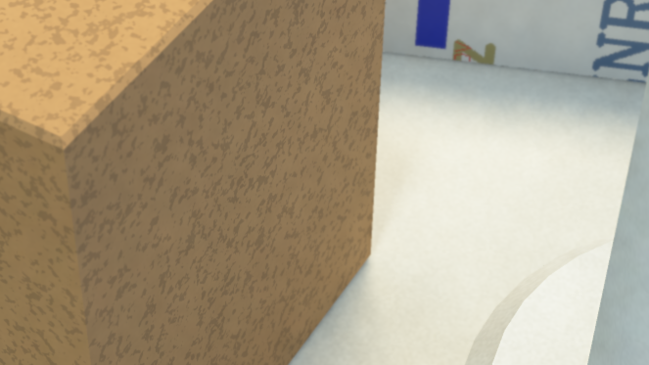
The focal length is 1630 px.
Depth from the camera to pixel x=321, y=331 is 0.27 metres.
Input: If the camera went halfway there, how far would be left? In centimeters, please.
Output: 13.5 centimetres.
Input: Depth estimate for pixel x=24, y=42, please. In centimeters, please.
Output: 18.3 centimetres.
